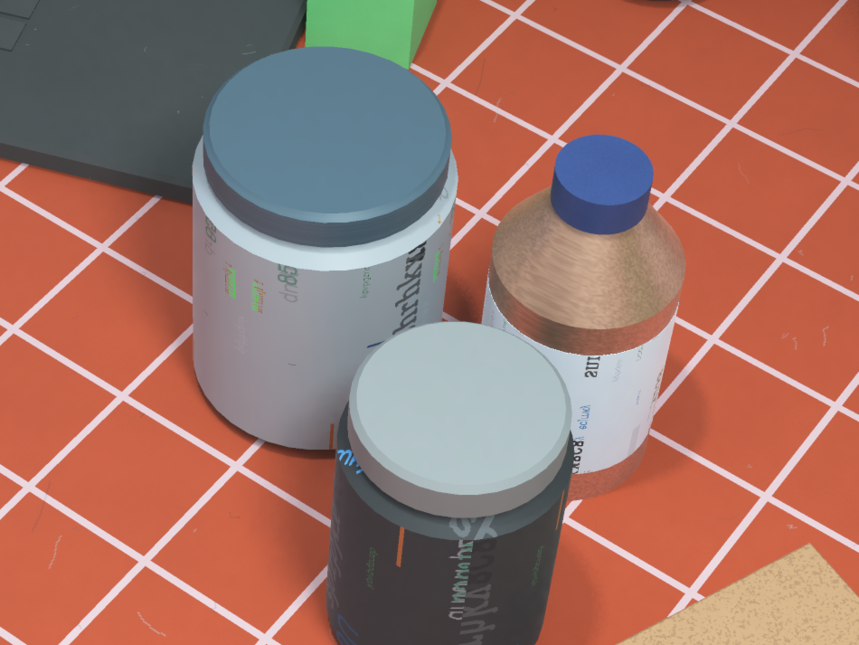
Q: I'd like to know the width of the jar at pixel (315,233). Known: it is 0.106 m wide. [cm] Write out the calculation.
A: Physical size ≈ 10.6 cm (from the question)
No estimate is needed, so the answer is 10.6 cm.
